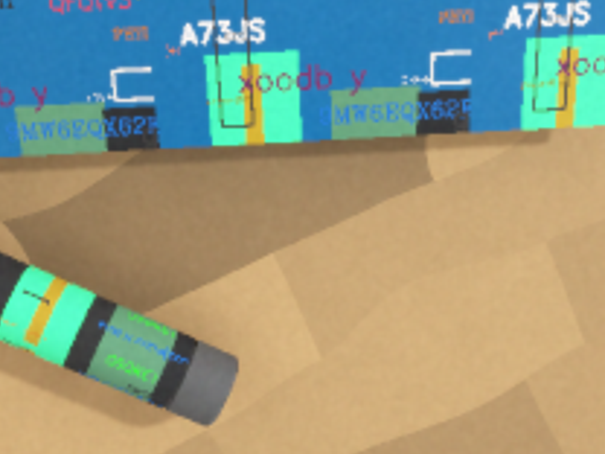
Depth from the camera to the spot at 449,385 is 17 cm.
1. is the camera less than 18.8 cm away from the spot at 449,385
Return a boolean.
True
